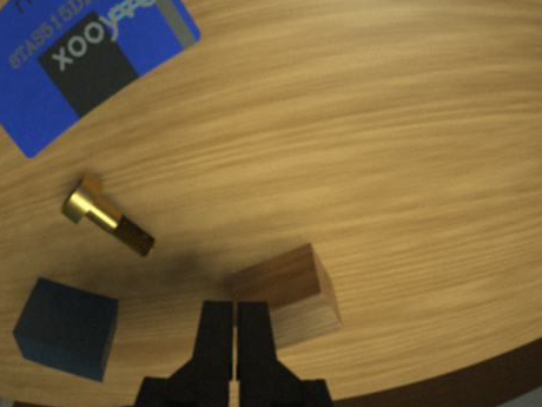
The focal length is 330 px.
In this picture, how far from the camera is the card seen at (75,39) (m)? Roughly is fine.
0.09

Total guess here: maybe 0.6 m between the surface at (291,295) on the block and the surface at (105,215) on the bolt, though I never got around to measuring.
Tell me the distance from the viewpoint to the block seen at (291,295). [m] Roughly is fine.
0.13

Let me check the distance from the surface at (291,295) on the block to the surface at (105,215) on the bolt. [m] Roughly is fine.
0.08

